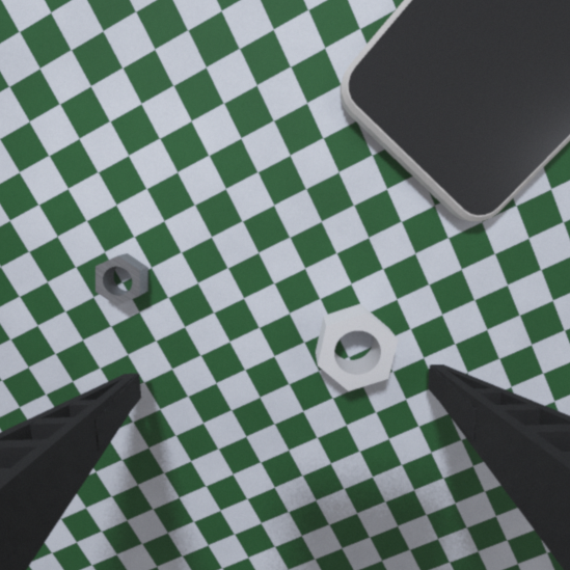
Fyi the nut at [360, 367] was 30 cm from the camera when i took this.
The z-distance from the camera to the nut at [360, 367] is 30 cm.
